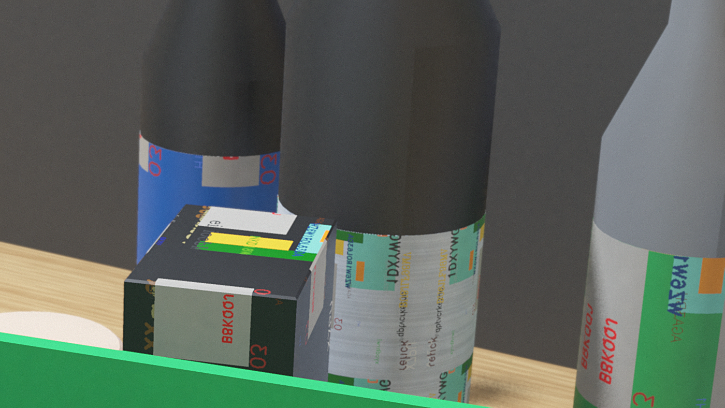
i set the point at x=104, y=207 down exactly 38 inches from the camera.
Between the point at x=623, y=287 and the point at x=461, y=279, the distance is 2.4 inches.
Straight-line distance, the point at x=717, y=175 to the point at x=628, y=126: 1.5 inches.
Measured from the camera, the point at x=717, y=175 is 24.7 inches away.
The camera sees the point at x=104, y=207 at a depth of 38 inches.
